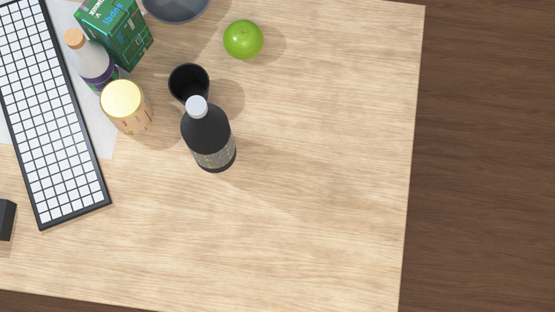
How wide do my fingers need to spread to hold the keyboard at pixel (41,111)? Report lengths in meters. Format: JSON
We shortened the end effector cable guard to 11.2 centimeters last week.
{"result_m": 0.13}
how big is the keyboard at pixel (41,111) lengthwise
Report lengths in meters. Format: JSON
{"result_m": 0.43}
